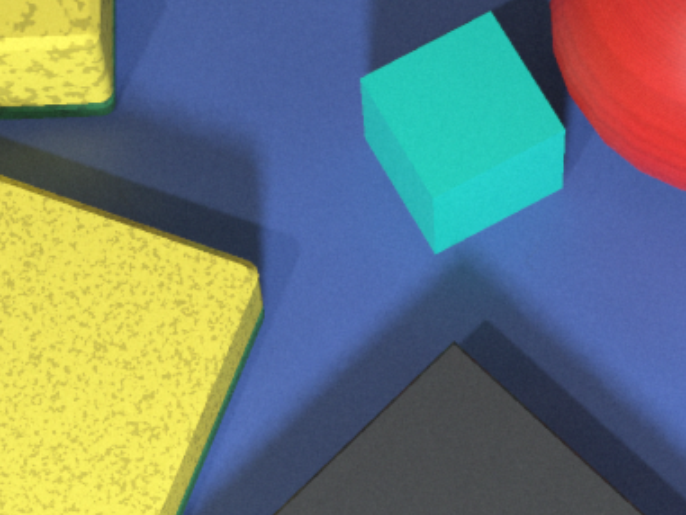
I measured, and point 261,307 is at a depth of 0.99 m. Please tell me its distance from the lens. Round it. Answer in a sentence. The camera depth at point 261,307 is 0.99 m.
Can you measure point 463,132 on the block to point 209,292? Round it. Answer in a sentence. Going straight from point 463,132 on the block to point 209,292 covers 0.08 m.
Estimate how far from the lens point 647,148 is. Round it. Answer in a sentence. The z-distance from the camera to point 647,148 is 0.96 m.
